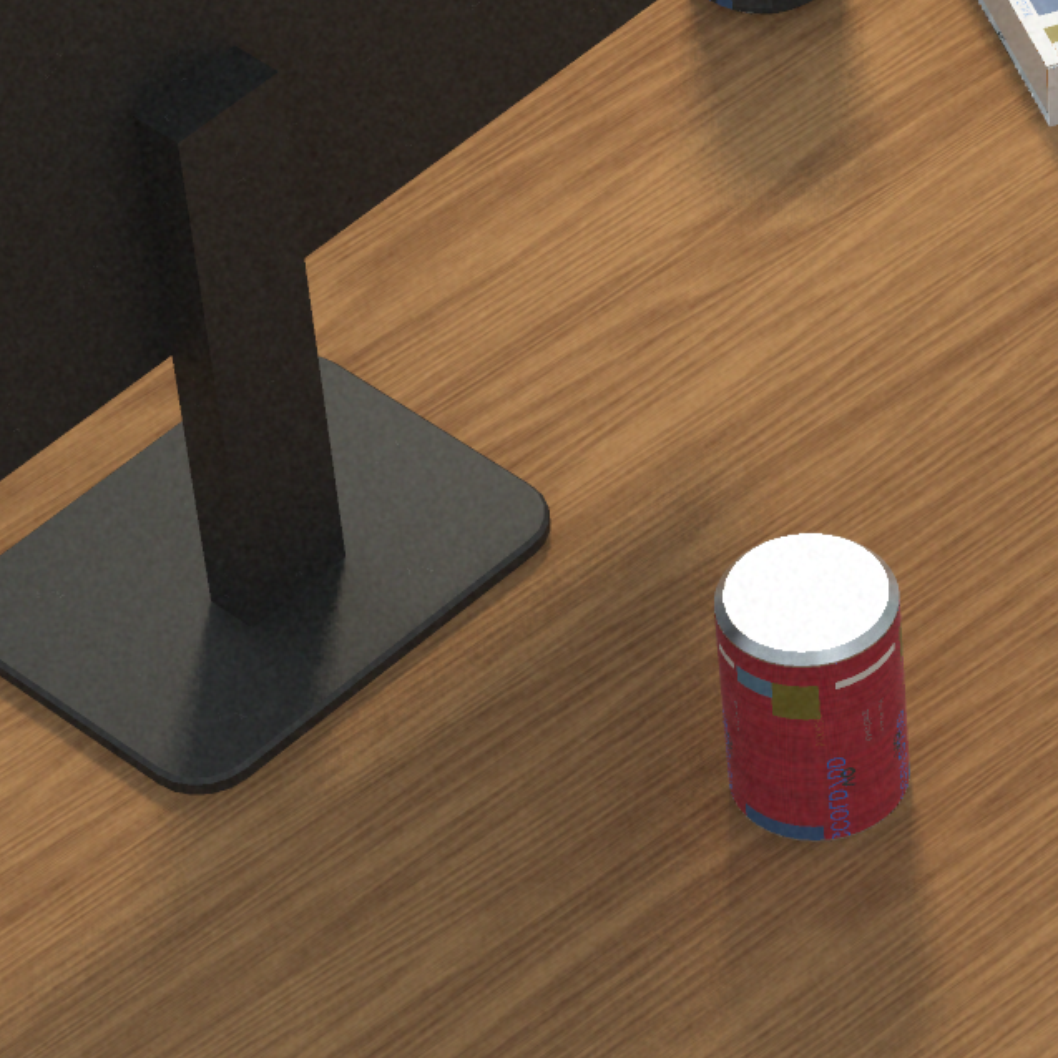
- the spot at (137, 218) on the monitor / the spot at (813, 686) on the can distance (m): 0.33
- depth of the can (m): 2.73
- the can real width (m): 0.07
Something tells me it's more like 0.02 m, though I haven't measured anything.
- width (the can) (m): 0.07
